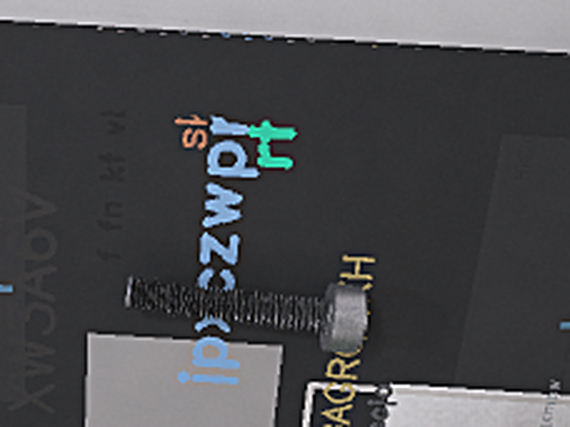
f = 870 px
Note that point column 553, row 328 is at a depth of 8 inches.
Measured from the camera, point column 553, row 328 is 8 inches away.
